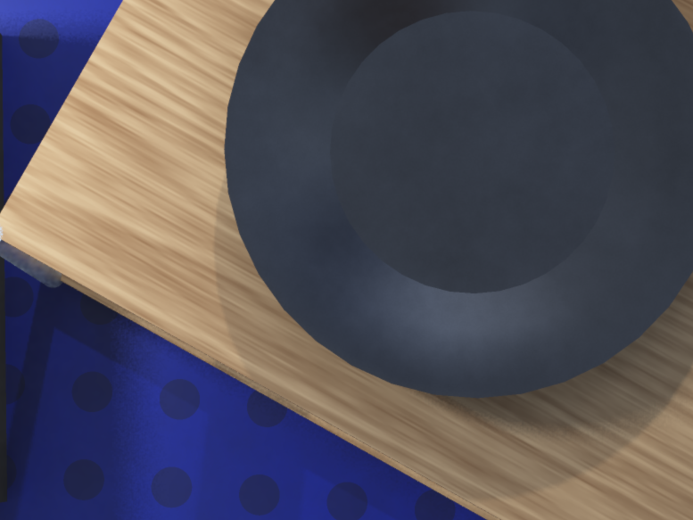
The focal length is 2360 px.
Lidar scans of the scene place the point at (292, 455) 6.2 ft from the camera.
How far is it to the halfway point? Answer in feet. 3.1
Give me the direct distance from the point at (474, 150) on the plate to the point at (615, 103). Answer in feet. 0.3
